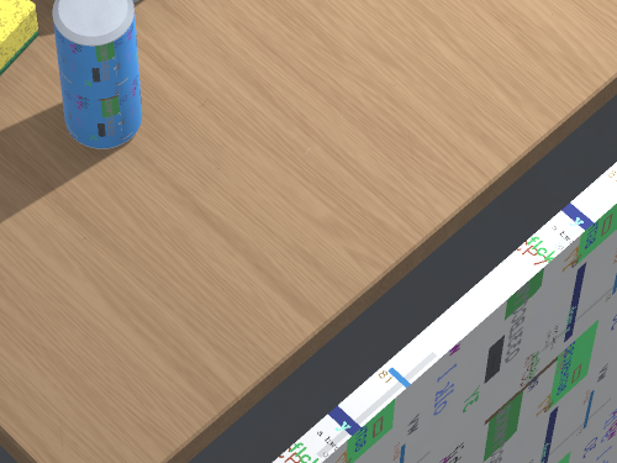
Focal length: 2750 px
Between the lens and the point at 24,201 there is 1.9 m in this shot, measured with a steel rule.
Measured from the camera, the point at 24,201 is 1.9 m away.
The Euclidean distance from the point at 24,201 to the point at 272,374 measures 0.22 m.
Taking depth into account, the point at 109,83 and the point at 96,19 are 0.05 m apart.
